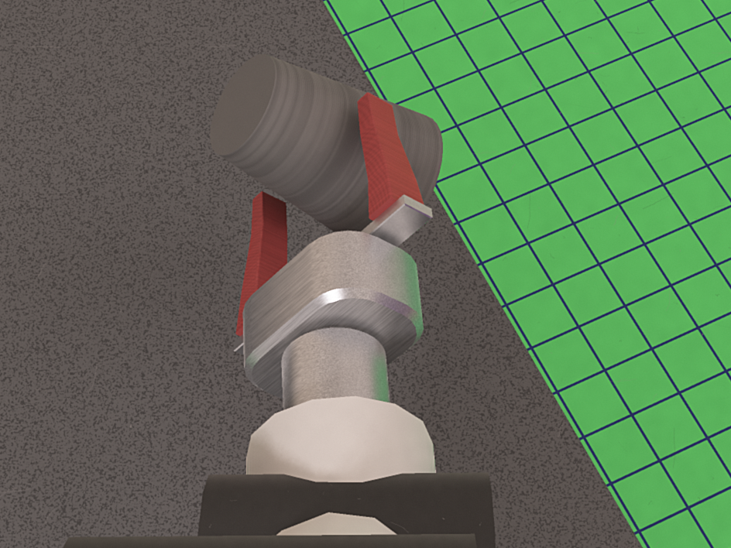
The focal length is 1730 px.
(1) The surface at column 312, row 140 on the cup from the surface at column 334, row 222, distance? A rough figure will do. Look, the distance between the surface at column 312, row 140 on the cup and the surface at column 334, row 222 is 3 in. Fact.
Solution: 3 in
